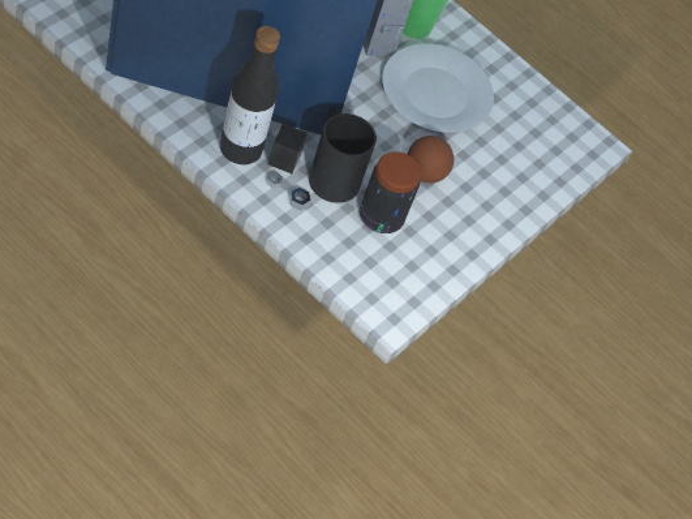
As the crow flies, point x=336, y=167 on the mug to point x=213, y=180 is 0.17 m.
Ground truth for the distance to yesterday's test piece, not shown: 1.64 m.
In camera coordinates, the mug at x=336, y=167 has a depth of 2 m.
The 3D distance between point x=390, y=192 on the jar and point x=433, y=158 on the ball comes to 0.12 m.
